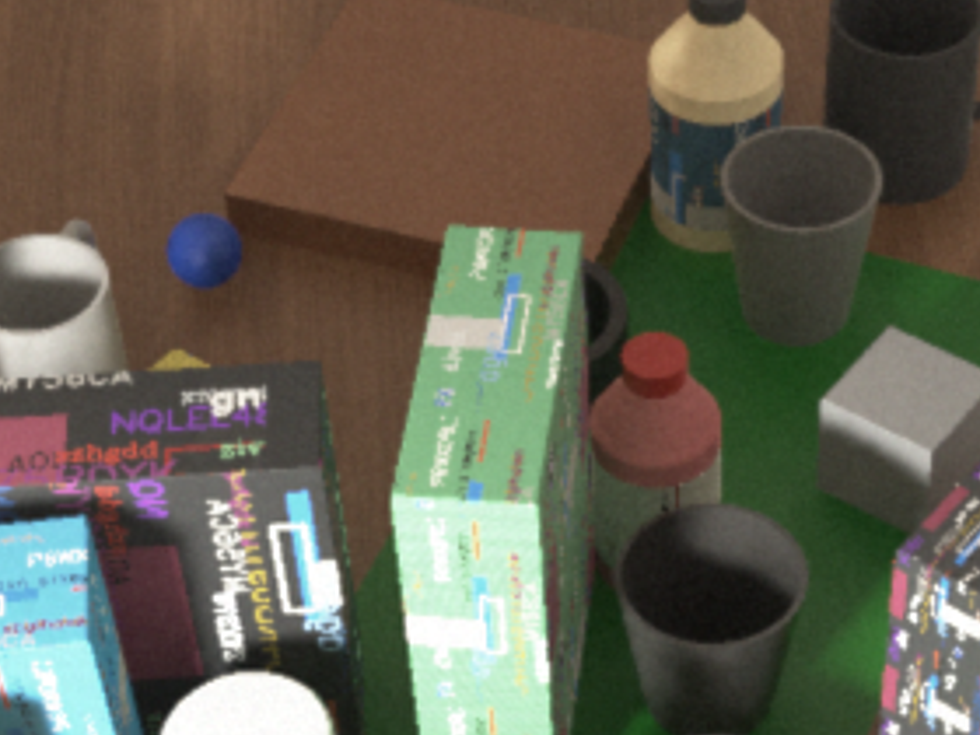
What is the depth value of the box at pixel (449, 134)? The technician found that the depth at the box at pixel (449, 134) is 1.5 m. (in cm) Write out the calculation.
Depth ~ 150.0 cm (your figure)
Answer: 150.0 cm
